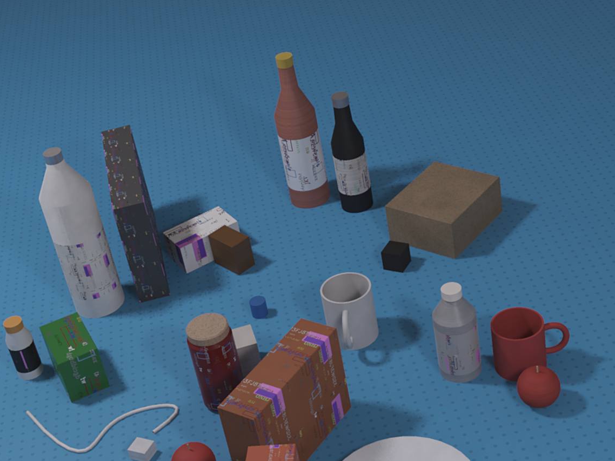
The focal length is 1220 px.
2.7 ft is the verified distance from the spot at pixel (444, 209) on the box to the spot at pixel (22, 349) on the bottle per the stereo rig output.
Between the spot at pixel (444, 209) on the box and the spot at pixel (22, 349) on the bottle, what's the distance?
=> 2.7 ft
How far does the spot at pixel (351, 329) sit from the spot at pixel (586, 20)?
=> 4.4 ft
